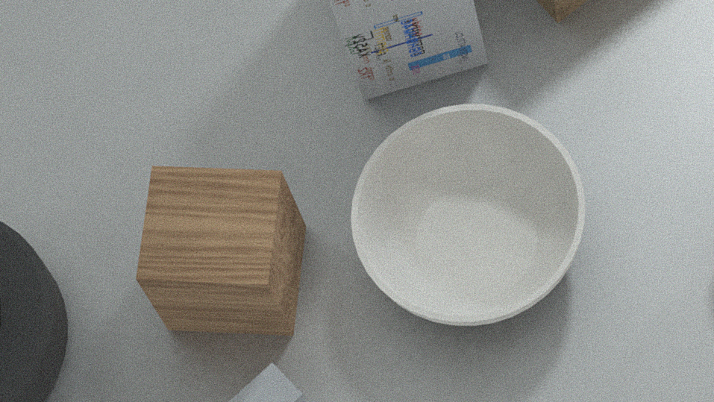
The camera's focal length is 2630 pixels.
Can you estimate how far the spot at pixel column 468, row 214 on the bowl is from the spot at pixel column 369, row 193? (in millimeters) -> 52 millimetres
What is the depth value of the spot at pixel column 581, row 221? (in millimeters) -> 1203 millimetres
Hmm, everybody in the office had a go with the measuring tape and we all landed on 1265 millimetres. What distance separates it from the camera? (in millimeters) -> 1265 millimetres
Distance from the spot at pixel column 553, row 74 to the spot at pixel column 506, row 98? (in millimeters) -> 27 millimetres
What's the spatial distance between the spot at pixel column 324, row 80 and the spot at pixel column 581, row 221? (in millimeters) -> 175 millimetres
